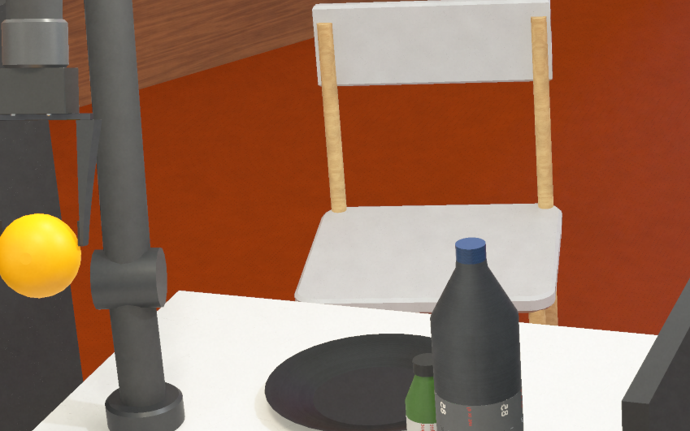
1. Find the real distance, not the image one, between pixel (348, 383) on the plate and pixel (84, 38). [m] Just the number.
3.63
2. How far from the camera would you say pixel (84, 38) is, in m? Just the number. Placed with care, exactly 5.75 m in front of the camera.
5.75
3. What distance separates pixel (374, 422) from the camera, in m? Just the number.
2.34
